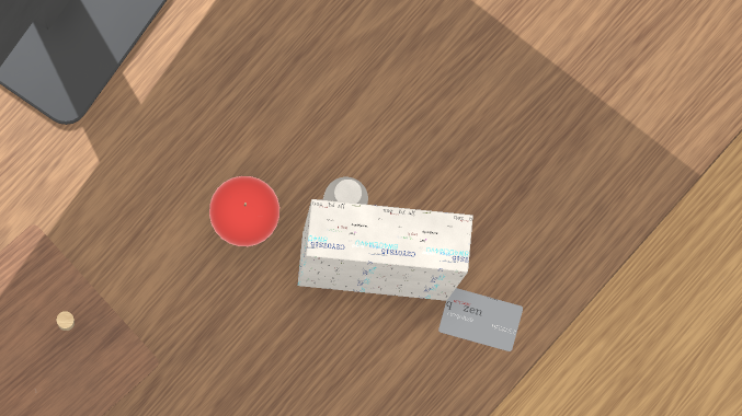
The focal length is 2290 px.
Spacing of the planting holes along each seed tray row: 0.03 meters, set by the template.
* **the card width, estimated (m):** 0.05
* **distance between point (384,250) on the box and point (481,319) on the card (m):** 0.25
